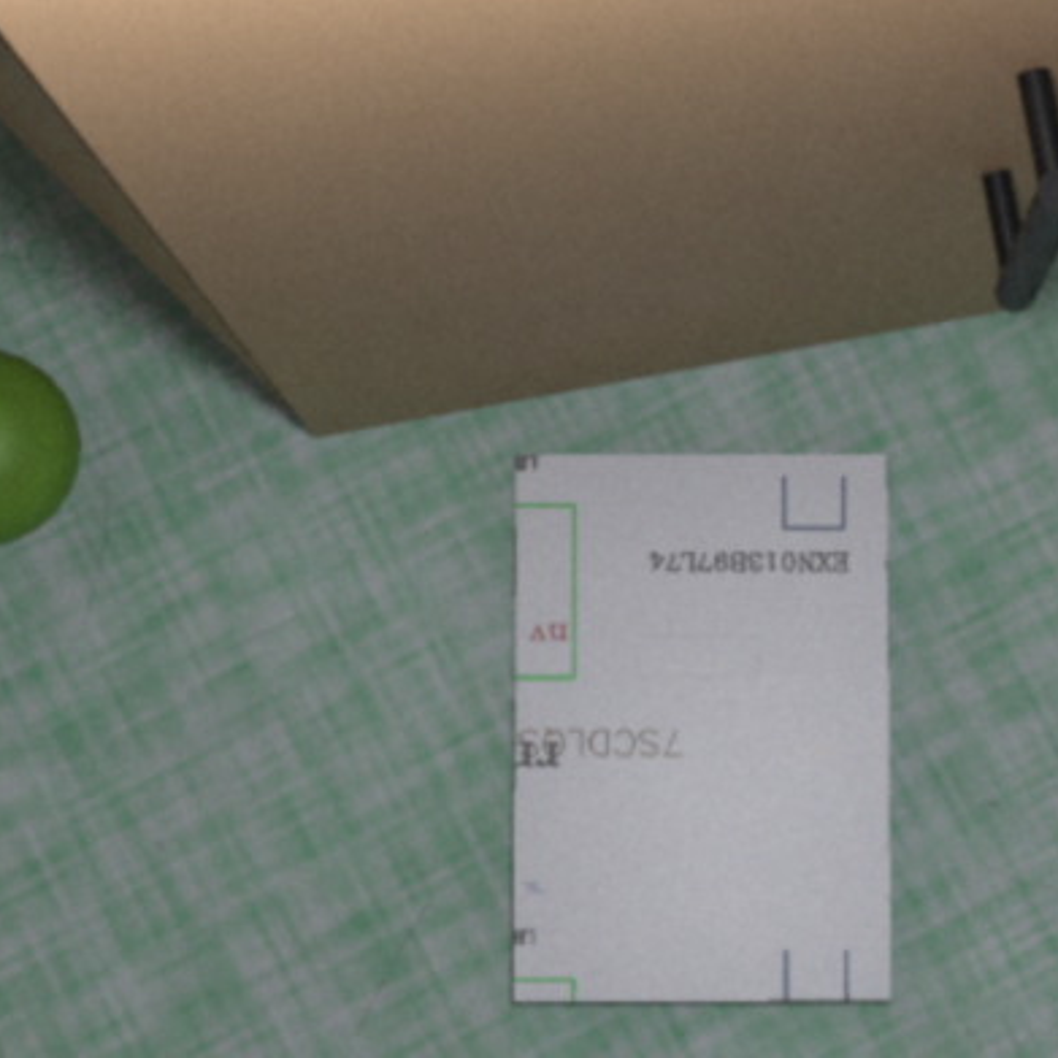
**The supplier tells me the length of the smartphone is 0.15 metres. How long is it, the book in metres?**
Roughly 0.17 metres.

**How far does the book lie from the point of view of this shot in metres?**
Roughly 1.3 metres.

